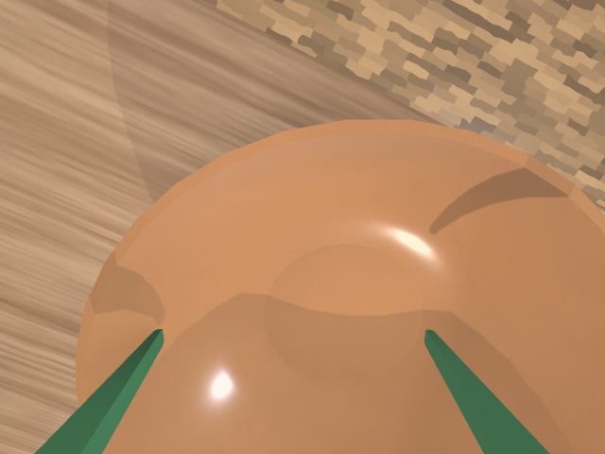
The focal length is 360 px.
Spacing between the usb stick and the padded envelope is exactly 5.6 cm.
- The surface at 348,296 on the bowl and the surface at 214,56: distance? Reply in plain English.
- That's roughly 11.3 cm.
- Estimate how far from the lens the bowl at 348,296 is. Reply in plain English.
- Somewhere near 16.2 cm.
